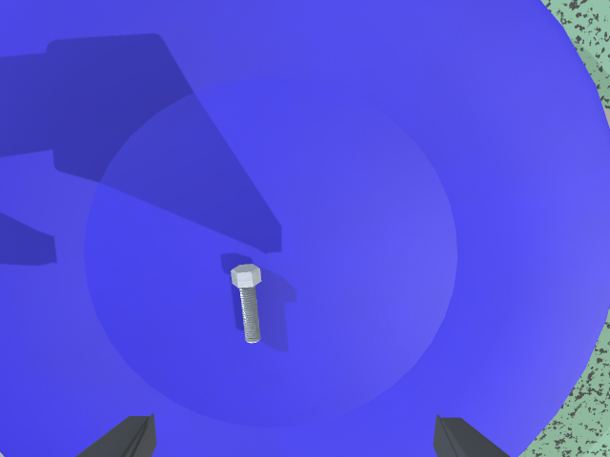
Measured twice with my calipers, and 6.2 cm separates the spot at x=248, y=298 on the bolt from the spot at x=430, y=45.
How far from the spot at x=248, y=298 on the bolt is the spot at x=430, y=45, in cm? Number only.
6.2
